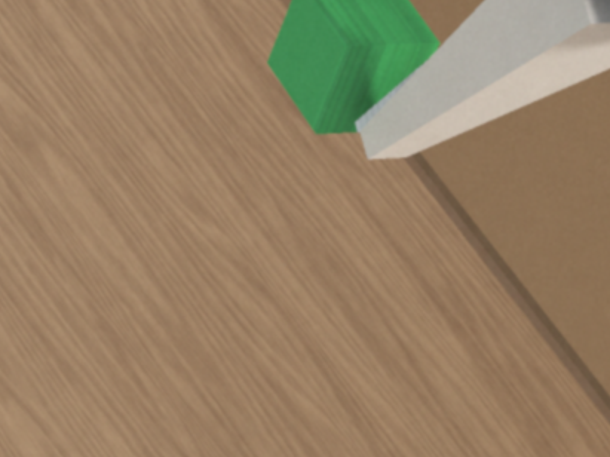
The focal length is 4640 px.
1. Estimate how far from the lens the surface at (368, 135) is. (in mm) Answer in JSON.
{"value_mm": 902}
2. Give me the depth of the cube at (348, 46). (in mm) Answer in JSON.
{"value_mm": 896}
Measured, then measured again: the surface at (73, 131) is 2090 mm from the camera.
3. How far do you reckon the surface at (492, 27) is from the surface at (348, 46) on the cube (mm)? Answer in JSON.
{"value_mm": 50}
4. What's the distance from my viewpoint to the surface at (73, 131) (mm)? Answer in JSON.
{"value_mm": 2090}
